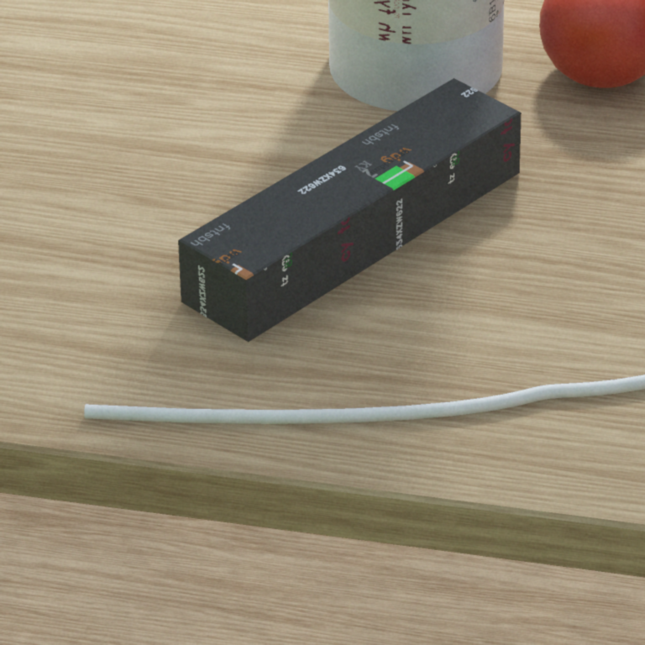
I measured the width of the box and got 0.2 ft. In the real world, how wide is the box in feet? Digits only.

0.2

